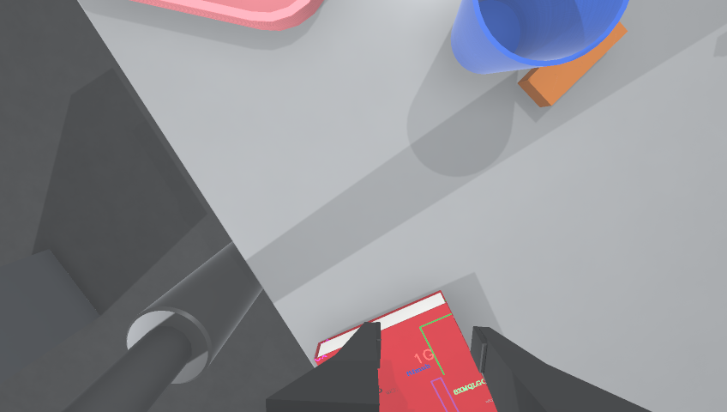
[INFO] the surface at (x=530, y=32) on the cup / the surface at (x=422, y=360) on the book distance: 12.1 inches
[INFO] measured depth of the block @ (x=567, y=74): 11 inches
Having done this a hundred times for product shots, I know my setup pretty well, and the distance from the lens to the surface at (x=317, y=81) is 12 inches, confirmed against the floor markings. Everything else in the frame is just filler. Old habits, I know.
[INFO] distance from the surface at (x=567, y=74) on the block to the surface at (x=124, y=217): 50.1 inches
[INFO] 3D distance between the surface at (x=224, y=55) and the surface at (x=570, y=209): 13.8 inches
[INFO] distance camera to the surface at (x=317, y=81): 12 inches
